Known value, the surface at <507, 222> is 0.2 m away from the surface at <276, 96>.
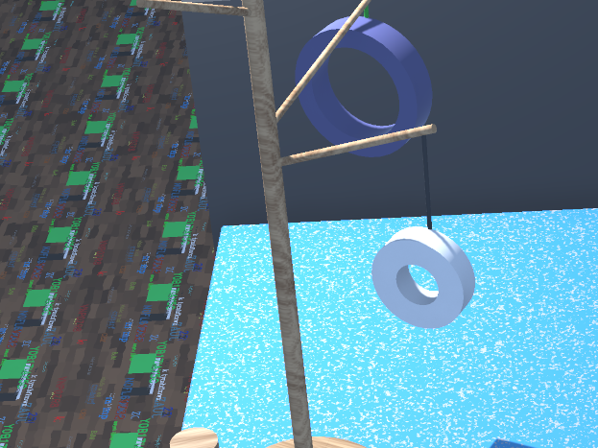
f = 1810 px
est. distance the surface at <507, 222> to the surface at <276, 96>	0.2 m
